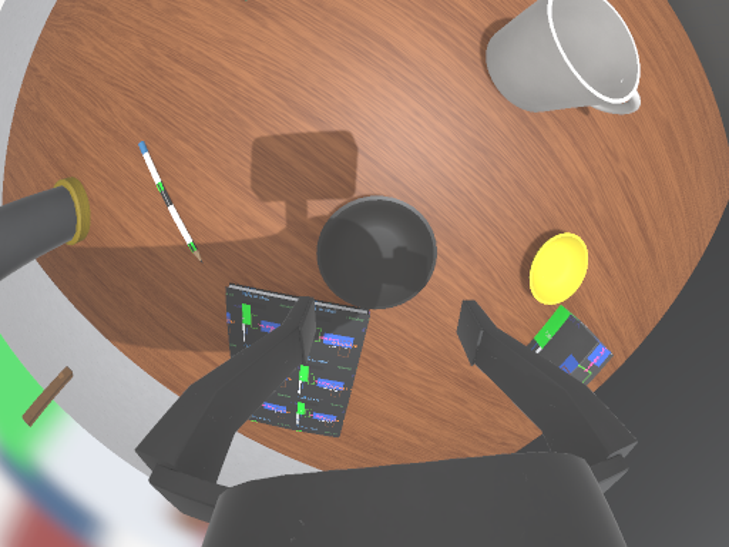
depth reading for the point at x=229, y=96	20 cm.
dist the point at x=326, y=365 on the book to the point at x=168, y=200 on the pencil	24 cm.
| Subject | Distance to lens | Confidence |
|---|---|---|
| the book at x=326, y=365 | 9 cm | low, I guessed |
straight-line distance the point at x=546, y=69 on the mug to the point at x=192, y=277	36 cm.
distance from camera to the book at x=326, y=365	30 cm.
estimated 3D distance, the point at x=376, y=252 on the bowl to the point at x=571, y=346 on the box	23 cm.
